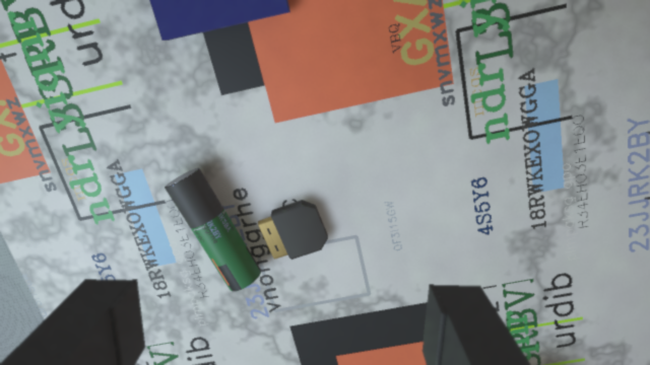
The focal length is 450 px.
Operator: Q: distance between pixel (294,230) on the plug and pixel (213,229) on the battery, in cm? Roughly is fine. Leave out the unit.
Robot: 4
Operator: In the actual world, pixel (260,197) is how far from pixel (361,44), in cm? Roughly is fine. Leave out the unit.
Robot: 10
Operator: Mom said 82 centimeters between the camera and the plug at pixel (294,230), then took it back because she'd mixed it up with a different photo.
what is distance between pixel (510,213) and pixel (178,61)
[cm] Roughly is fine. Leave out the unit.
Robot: 20
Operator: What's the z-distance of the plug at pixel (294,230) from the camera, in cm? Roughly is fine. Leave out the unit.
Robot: 25
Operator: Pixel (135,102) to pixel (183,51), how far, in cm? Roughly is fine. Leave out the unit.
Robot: 4
